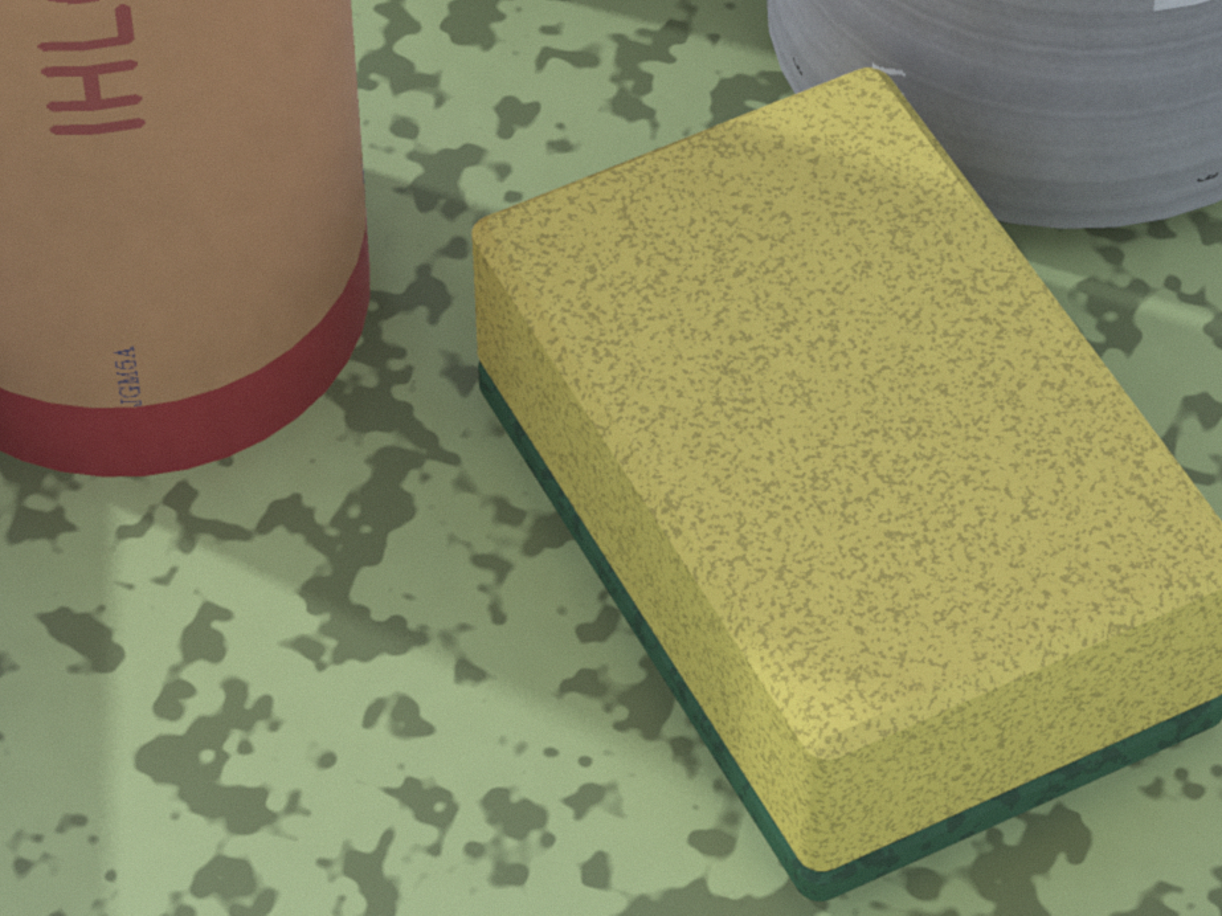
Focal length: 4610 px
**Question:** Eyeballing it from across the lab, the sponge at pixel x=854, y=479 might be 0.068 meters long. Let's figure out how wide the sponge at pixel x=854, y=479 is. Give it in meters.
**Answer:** 0.068 meters

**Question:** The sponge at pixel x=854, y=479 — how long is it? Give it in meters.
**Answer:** 0.099 meters

